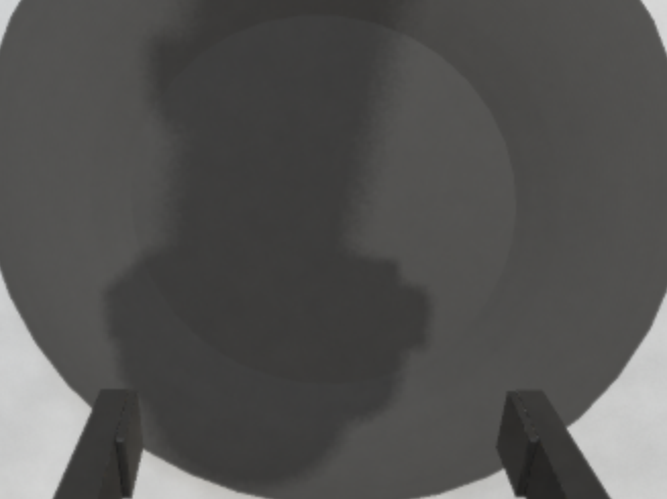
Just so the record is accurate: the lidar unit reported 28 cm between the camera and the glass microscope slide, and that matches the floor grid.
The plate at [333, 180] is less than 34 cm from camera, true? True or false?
true
